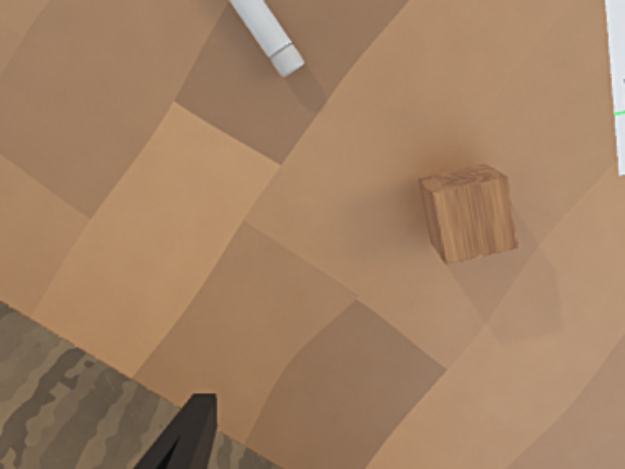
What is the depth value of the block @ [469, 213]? 21.2 cm.
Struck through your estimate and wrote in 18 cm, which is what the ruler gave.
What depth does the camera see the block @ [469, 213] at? 18 cm.
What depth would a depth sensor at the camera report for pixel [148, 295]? 21.4 cm.
